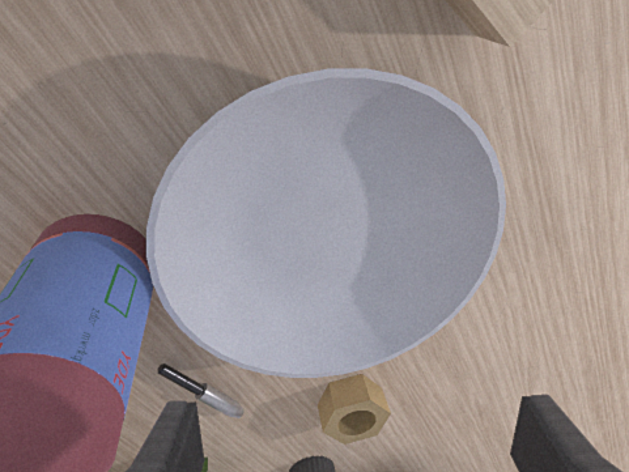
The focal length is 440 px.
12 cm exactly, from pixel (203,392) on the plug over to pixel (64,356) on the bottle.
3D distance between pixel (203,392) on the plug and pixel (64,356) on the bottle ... 12 cm.
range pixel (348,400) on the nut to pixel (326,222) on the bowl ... 11 cm.
